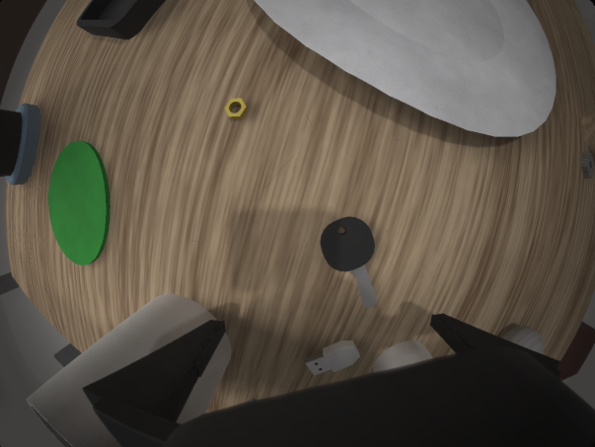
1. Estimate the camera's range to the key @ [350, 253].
It's about 107 millimeters away.
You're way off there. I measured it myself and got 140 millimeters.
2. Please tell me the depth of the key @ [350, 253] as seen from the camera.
The camera is 140 millimeters from the key @ [350, 253].
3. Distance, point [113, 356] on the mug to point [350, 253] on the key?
150 millimeters
